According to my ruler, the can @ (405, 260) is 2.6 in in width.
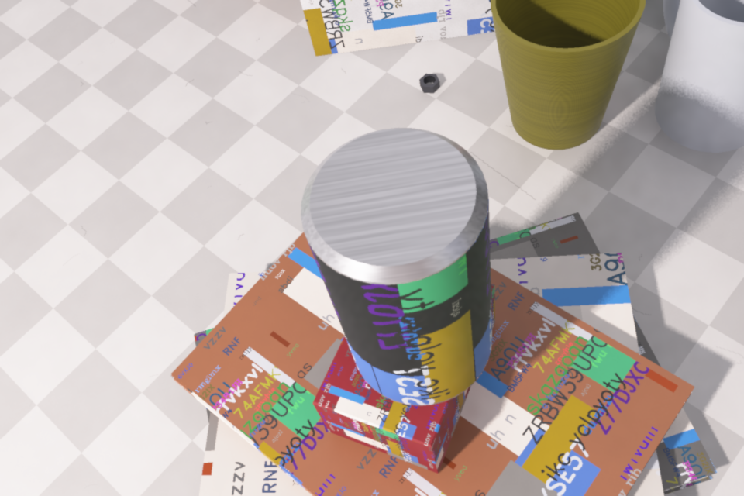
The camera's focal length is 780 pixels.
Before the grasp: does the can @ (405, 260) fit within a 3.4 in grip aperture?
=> Yes.
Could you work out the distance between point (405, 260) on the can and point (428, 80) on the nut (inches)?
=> About 13.8 in.
